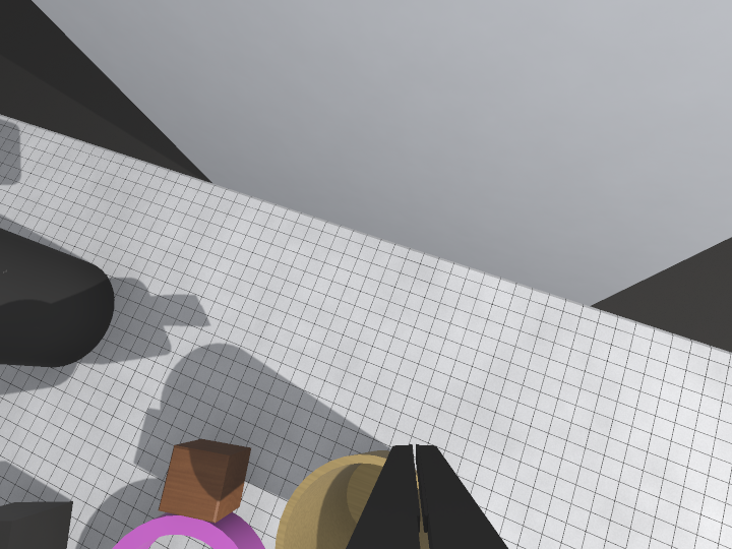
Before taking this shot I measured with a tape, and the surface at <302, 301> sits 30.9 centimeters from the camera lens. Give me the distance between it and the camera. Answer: 30.9 centimeters
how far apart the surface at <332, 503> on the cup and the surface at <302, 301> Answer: 13.5 centimeters
